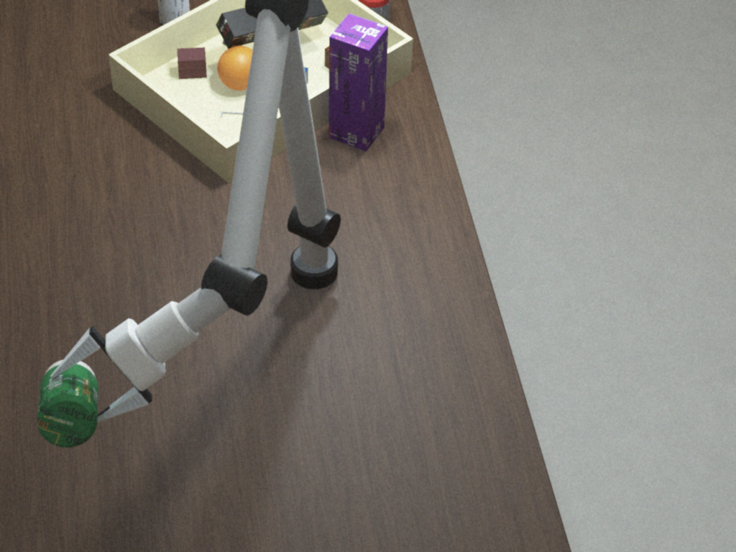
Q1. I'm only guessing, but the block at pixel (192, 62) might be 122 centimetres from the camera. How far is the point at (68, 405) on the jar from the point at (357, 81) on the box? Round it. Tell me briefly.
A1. Straight line: 86 centimetres.

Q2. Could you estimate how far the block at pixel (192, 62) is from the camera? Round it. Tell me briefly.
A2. I'd estimate 275 centimetres.

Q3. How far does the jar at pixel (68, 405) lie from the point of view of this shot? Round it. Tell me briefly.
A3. That's 192 centimetres.

